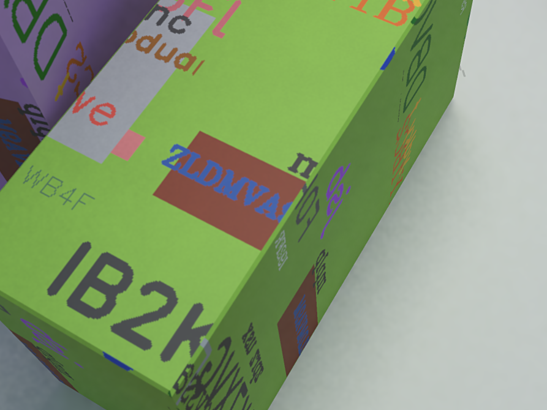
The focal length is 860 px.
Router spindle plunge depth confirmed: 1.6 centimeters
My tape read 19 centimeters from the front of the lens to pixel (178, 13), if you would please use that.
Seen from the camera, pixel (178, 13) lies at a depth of 19 centimeters.
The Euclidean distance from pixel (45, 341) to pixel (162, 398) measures 4 centimeters.
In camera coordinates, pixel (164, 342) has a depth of 15 centimeters.
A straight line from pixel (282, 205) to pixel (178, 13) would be 5 centimeters long.
